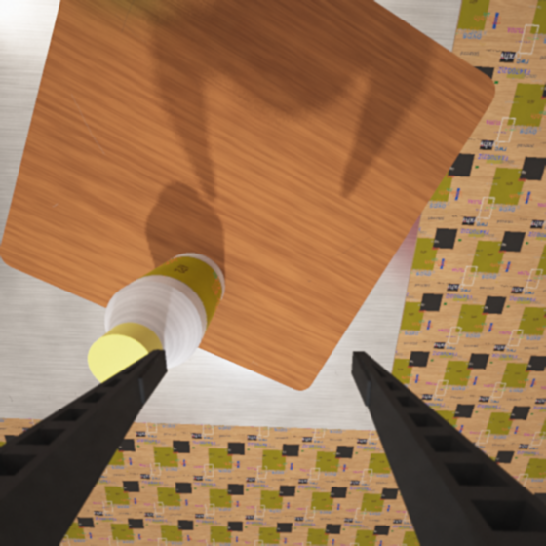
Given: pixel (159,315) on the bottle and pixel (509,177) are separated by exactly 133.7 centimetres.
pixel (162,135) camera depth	21.1 centimetres
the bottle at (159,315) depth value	14.4 centimetres
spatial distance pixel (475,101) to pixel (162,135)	24.4 centimetres
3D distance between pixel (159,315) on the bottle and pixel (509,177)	133.7 centimetres
